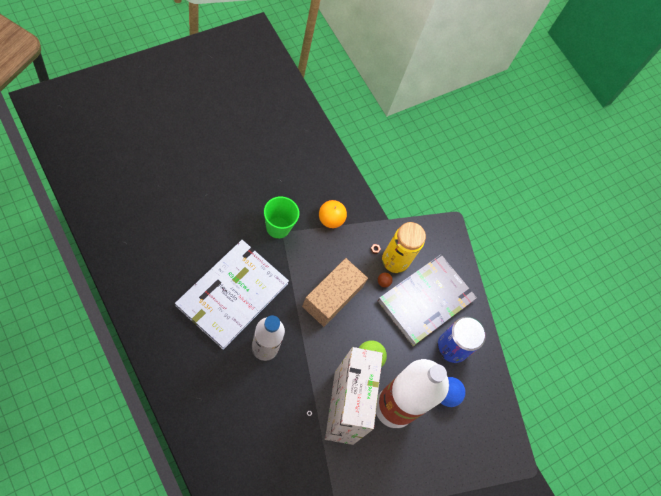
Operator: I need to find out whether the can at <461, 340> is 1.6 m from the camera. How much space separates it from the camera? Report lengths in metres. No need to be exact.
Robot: About 1.5 m from the camera.
